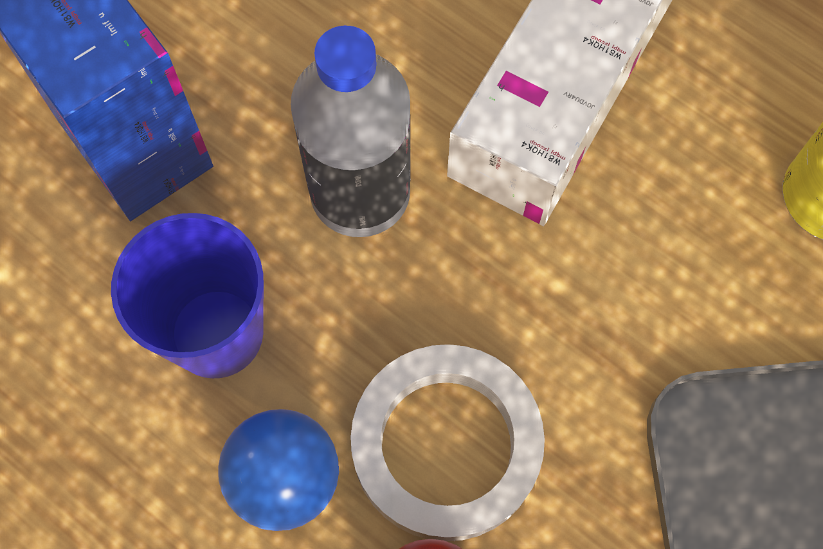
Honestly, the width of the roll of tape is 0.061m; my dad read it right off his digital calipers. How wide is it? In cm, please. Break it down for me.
True size ≈ 6.1 cm (from the question)
So the width is 6.1 cm.
